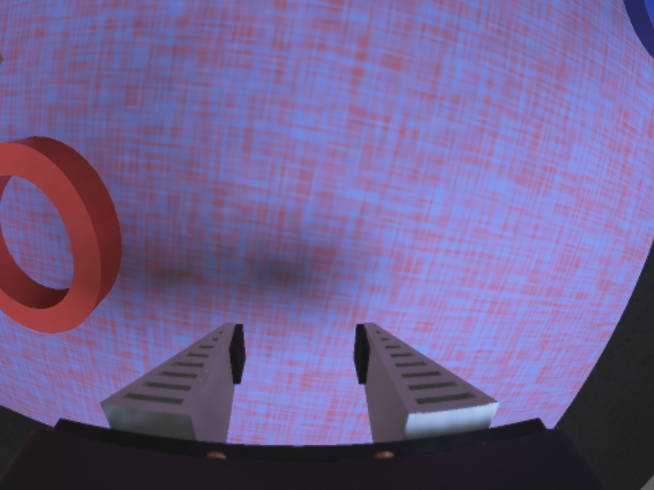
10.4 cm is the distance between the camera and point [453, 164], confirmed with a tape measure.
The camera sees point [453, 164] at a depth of 10.4 cm.
